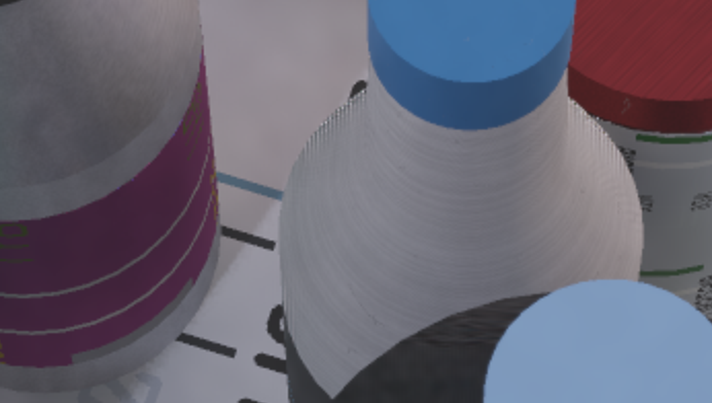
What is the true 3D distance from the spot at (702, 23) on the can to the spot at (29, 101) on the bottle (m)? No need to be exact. 0.12 m
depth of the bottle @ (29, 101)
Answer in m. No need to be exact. 0.69 m
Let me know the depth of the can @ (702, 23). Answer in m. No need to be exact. 0.69 m
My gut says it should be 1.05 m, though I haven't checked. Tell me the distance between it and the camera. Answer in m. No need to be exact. 0.69 m
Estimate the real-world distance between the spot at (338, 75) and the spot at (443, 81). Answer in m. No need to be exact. 0.25 m
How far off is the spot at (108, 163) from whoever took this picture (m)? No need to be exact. 0.71 m
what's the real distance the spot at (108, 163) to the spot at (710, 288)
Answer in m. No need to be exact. 0.13 m
